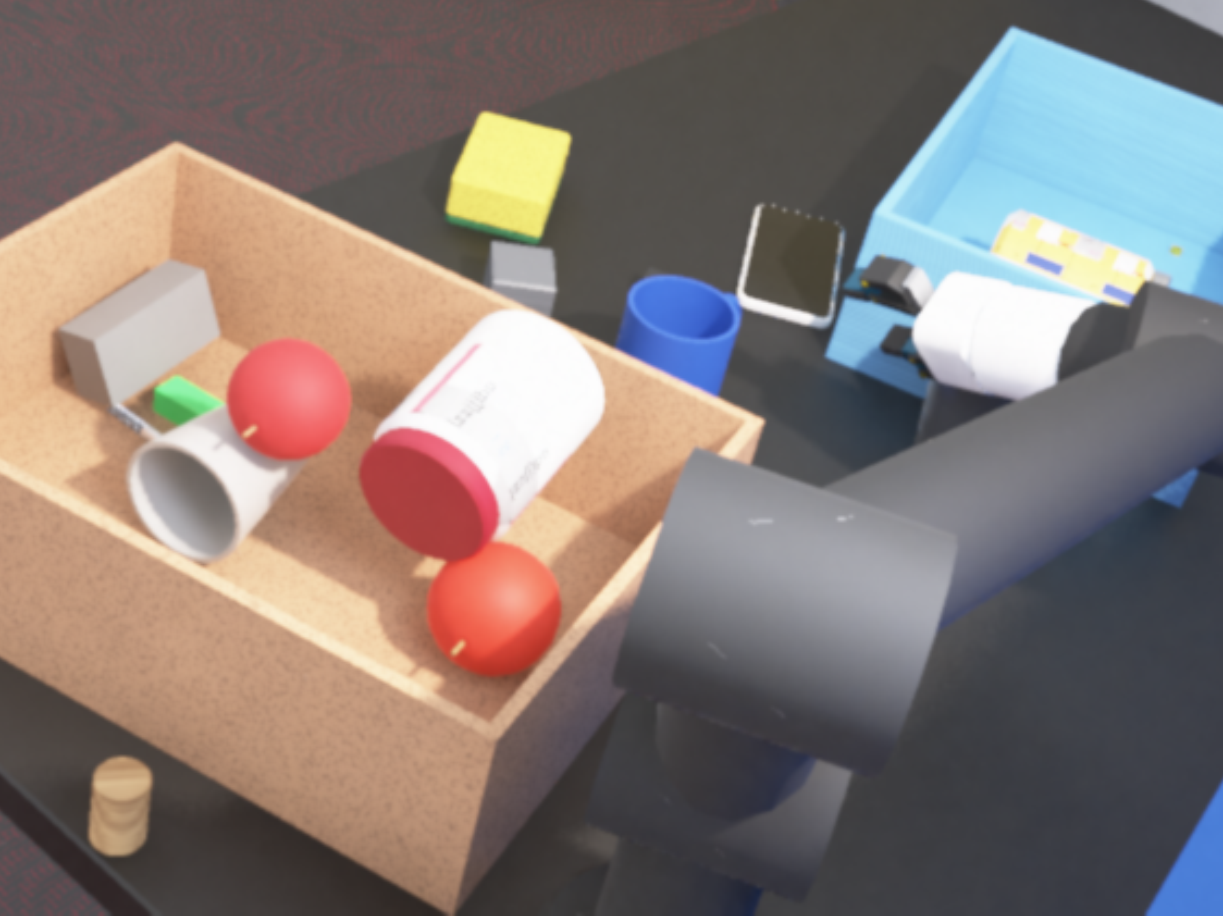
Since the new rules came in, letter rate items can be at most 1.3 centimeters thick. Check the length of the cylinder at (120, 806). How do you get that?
Distance ≈ 88.6 cm
Edges: (115, 854), (124, 757)
Size in the image = √((124 - 115)² + (854 - 757)²) = 97 px
Focal length ≈ 1930 px
Physical size = distance × size in the image / focal length = 88.6 × 97 / 1930 = 4.5 cm
